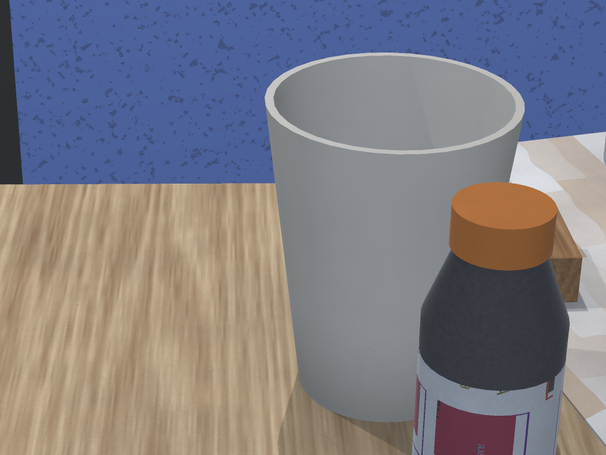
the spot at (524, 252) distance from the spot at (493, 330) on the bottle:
2.5 centimetres
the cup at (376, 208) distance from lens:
50.7 centimetres
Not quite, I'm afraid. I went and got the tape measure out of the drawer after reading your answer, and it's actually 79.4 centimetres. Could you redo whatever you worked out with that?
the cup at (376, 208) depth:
79.4 centimetres
